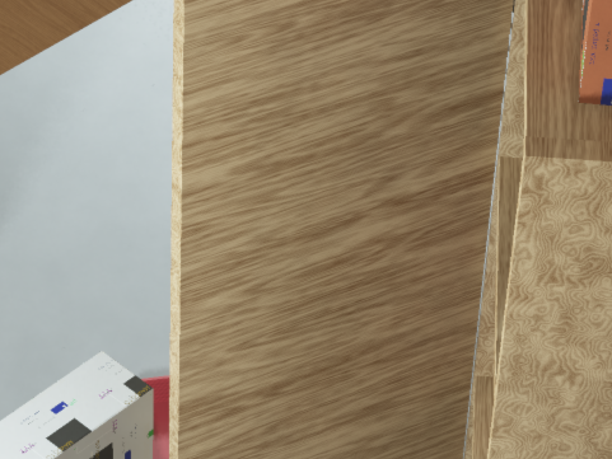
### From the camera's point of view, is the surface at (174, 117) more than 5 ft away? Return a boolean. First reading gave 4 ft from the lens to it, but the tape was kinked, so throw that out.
True

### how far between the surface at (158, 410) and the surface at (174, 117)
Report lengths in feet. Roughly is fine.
About 2 ft apart.

